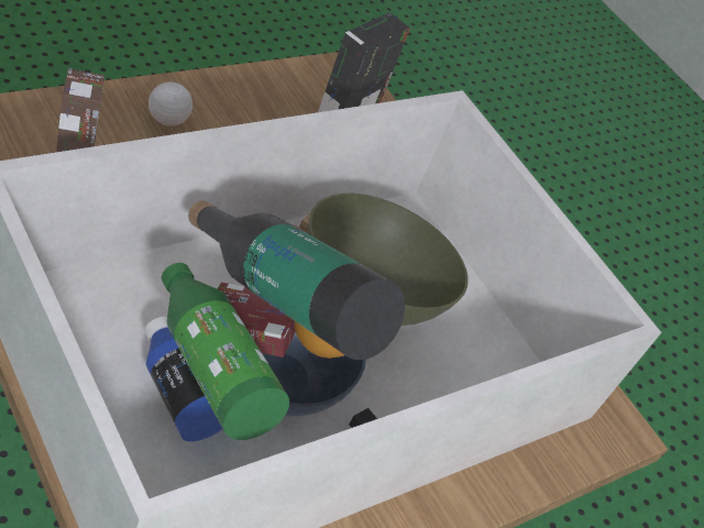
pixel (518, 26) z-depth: 3616 mm.
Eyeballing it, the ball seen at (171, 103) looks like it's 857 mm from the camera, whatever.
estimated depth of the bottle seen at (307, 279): 903 mm.
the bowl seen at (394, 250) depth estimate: 1234 mm.
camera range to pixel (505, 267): 1273 mm.
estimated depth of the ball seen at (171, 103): 1305 mm.
